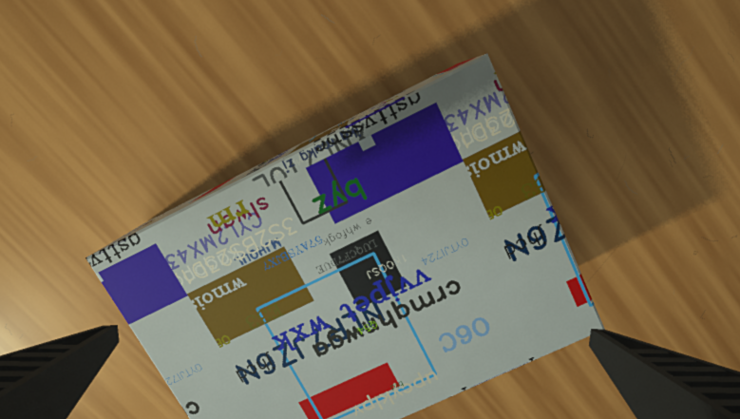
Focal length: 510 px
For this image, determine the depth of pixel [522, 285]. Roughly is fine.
16 cm

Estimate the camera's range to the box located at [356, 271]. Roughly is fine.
16 cm

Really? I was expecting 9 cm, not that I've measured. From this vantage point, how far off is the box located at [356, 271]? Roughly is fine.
16 cm

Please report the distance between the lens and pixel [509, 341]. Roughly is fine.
16 cm

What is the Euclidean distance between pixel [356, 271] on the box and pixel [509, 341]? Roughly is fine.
5 cm

